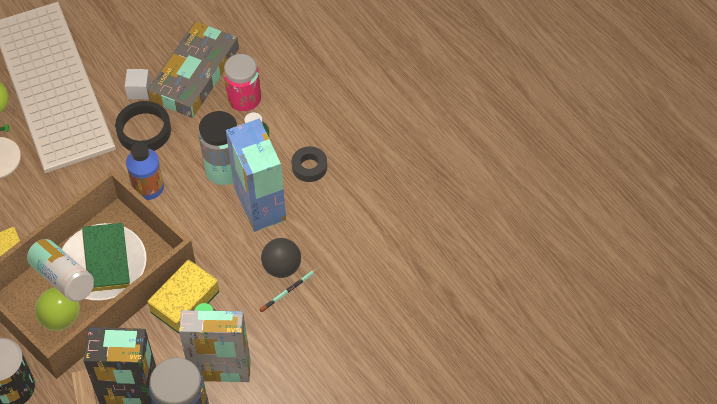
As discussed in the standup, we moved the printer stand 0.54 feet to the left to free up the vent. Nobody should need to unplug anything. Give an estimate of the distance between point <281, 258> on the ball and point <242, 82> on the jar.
1.1 feet or so.

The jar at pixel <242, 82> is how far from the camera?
Close to 8.3 feet.

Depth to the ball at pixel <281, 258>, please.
The ball at pixel <281, 258> sits about 7.8 feet away.

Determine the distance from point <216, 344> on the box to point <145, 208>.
It's about 1.1 feet.

